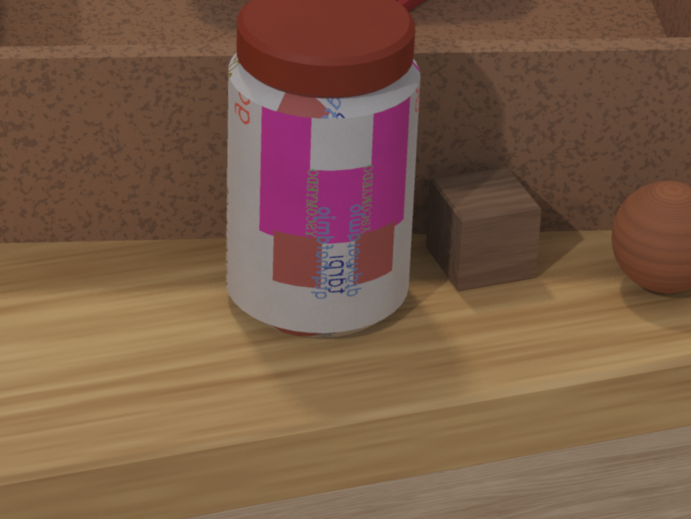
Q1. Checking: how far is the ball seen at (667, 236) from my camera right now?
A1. About 914 millimeters.

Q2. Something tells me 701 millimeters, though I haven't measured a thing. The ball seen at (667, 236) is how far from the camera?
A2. About 914 millimeters.

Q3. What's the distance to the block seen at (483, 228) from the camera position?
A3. About 925 millimeters.

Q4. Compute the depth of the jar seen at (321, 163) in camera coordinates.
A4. About 864 millimeters.

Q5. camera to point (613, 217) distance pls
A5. About 972 millimeters.

